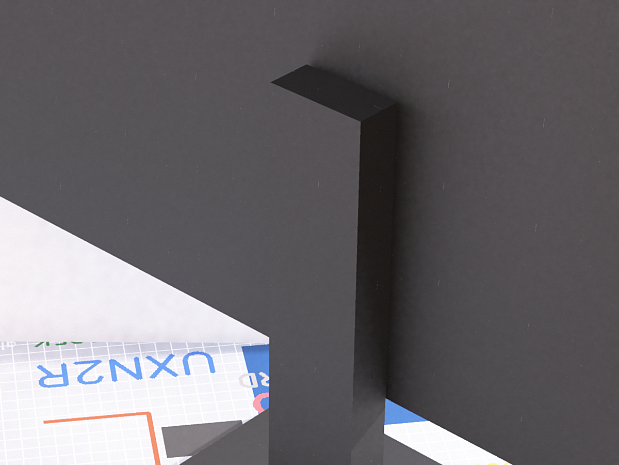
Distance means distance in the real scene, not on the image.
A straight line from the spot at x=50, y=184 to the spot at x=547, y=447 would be 339 millimeters long.
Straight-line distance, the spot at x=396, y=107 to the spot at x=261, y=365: 343 millimeters.
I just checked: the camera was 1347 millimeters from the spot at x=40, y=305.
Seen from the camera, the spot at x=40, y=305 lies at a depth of 1347 millimeters.
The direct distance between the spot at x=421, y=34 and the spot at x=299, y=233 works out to 124 millimeters.
